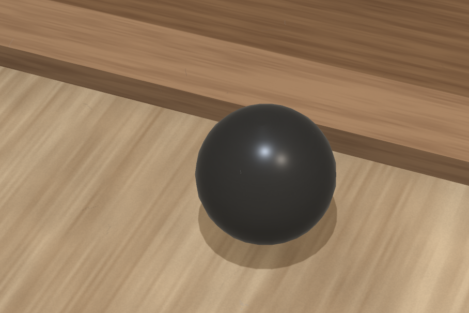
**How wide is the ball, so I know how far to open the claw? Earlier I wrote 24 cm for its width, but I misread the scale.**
5.5 cm

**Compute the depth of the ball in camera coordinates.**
45.5 cm

